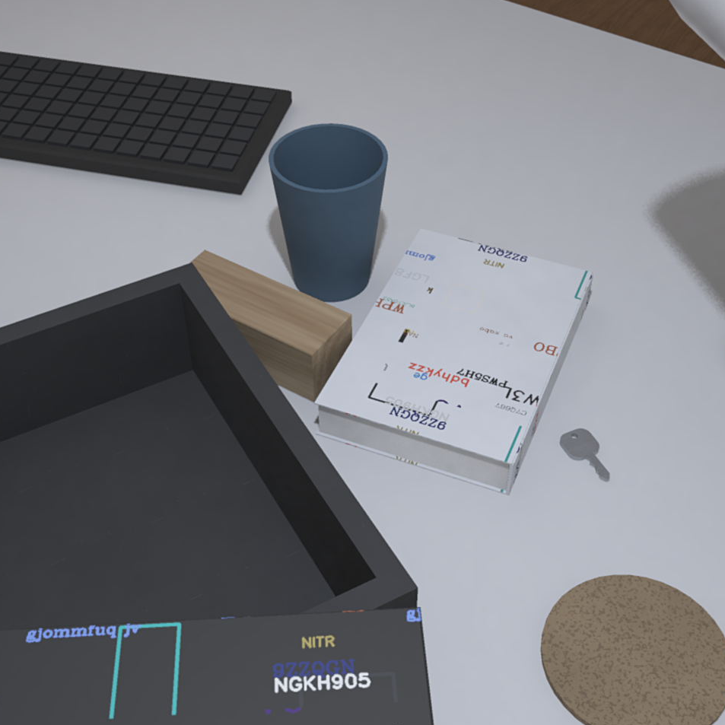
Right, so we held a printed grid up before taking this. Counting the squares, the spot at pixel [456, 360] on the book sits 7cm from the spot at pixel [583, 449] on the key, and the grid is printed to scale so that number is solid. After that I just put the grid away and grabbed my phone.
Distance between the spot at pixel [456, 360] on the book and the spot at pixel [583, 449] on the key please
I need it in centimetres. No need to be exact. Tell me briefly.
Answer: Straight line: 7cm.
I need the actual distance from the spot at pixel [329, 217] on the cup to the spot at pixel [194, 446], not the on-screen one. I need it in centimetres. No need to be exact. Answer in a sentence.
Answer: I get 12cm.
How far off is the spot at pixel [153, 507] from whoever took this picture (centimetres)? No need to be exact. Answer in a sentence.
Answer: The camera is 48cm from the spot at pixel [153, 507].
